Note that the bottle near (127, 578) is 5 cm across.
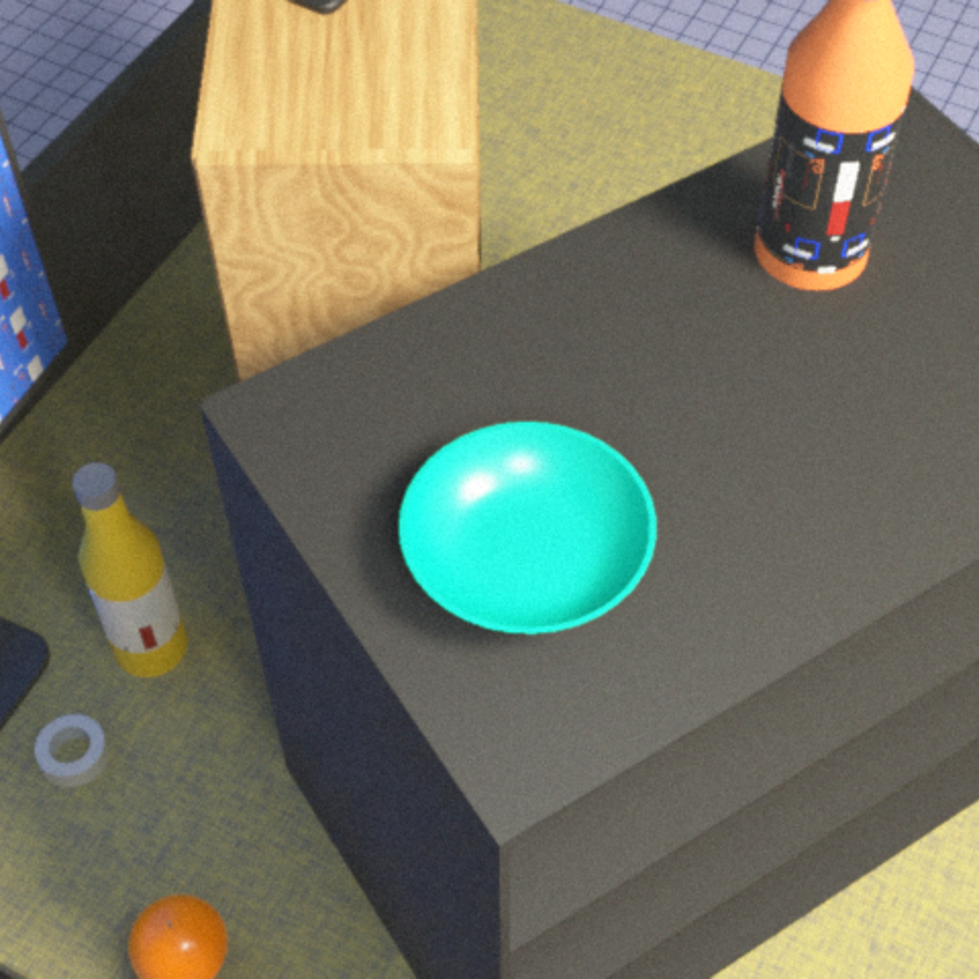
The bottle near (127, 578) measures 5 cm across.
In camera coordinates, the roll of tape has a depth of 112 cm.
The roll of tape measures 4 cm across.
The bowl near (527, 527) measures 11 cm across.
